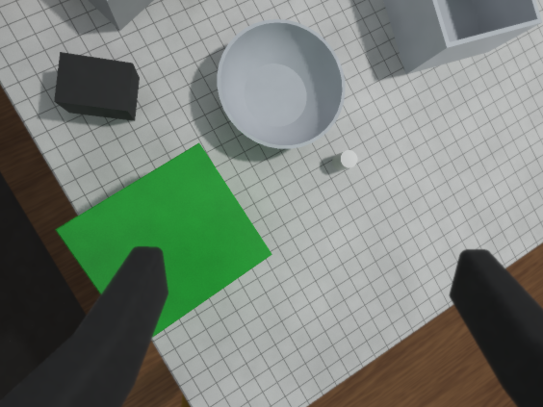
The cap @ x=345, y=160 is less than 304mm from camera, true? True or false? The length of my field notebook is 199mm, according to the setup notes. false
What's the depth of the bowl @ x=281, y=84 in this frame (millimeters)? The bowl @ x=281, y=84 has a depth from the camera of 378mm.
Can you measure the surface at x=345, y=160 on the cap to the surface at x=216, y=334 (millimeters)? The segment joining the surface at x=345, y=160 on the cap and the surface at x=216, y=334 has a length of 200mm.
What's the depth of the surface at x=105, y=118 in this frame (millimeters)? The z-distance from the camera to the surface at x=105, y=118 is 354mm.
